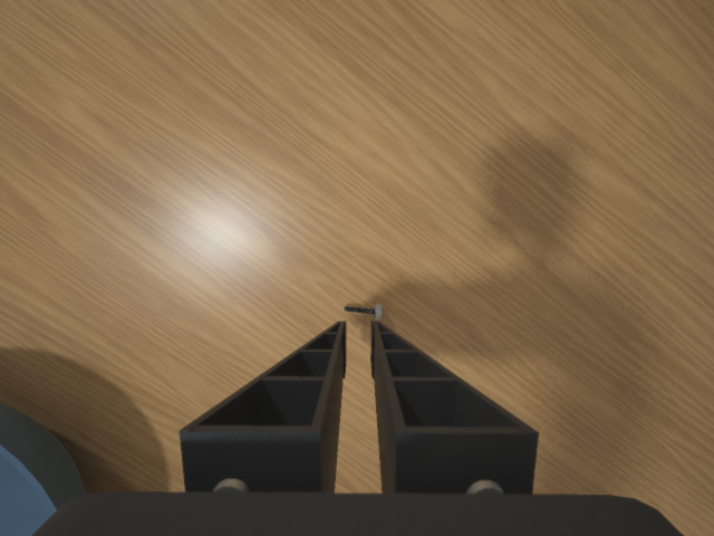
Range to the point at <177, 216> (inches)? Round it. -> 6 inches
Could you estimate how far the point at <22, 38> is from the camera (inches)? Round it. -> 5 inches
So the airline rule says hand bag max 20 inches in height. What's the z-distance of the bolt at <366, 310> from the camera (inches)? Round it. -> 6 inches
